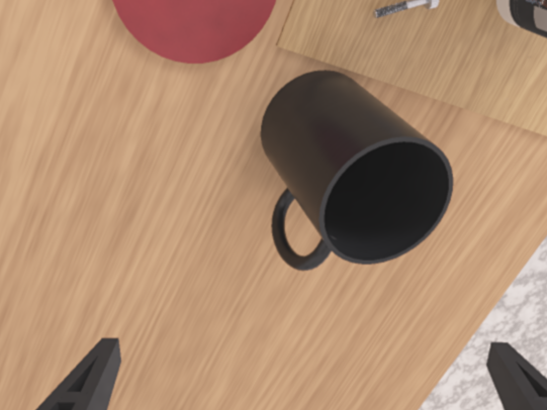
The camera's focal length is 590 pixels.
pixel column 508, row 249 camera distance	575 millimetres
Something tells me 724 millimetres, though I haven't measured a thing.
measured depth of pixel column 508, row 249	575 millimetres
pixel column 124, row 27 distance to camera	356 millimetres
